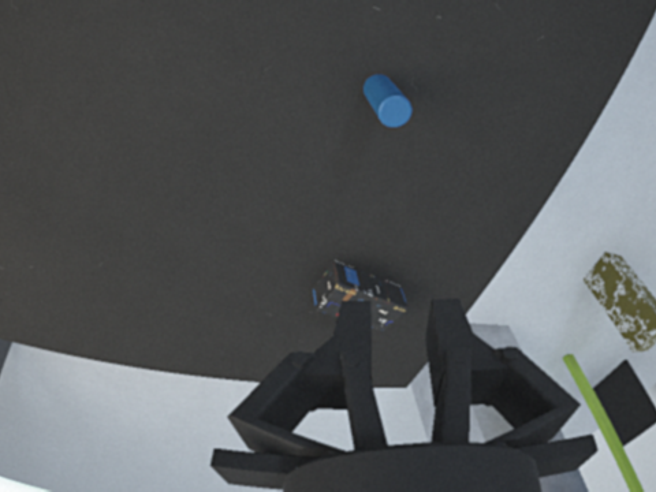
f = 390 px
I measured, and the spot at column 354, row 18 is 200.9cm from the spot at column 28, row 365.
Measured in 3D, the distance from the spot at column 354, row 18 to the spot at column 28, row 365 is 200.9cm.
